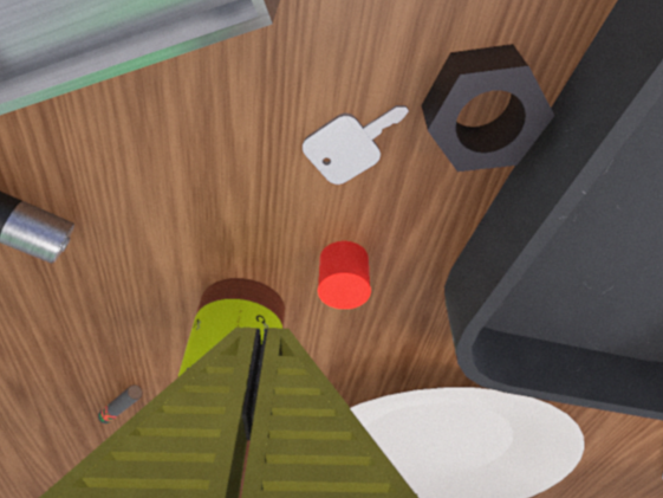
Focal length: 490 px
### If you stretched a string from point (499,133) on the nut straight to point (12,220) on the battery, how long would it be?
20.6 cm.

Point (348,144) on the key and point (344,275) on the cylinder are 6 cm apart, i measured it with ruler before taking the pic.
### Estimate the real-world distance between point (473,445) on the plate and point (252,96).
31.2 cm.

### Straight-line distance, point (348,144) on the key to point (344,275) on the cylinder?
6 cm.

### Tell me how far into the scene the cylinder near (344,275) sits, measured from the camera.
22.6 cm.

